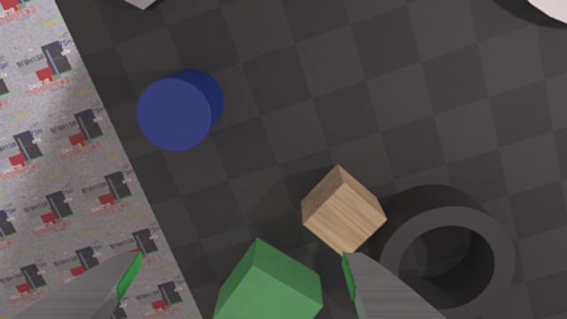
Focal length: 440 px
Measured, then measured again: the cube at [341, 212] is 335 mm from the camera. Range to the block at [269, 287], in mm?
354 mm
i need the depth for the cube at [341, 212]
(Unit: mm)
335 mm
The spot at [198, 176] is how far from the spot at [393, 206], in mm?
168 mm
